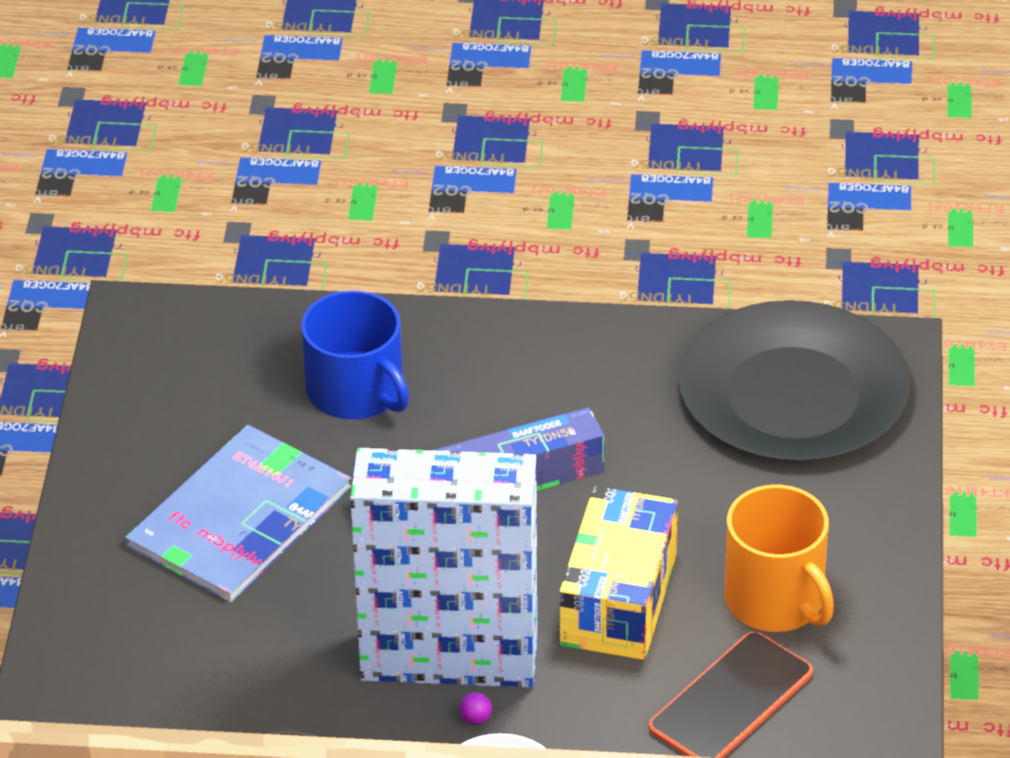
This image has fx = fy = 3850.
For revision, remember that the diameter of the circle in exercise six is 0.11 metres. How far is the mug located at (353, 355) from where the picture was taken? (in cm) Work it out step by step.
Physical span ≈ 8.7 cm
Endpoints: (304, 360), (400, 349)
Span in the image = √((400 - 304)² + (360 - 349)²) = 97 px
Depth = focal length · physical span / span in the image = 3850 · 8.7 / 97 = 345.3 cm
